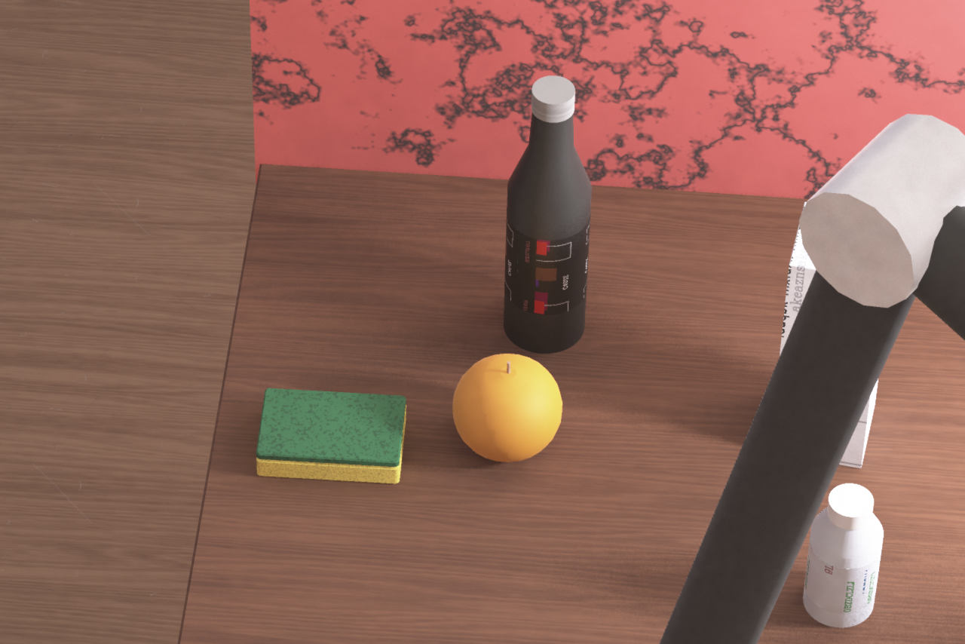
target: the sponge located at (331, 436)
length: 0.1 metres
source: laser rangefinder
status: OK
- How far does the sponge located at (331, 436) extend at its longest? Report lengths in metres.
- 0.1 metres
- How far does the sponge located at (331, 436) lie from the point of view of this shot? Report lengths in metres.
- about 2.65 metres
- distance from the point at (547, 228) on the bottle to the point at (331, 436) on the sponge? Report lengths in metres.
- about 0.21 metres
